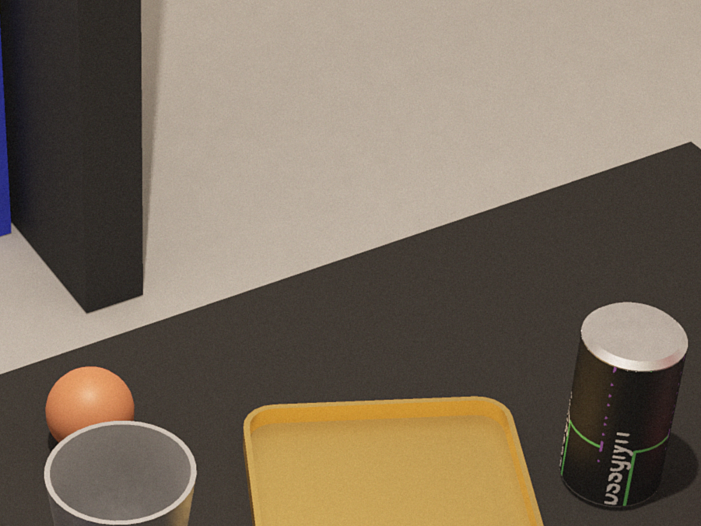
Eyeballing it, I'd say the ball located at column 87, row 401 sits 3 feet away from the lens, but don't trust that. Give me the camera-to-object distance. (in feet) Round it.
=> 4 feet
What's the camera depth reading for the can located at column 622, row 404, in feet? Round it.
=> 4 feet
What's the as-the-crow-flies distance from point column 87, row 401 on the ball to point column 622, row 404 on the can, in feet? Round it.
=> 1 foot
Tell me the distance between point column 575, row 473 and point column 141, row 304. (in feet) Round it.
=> 5 feet
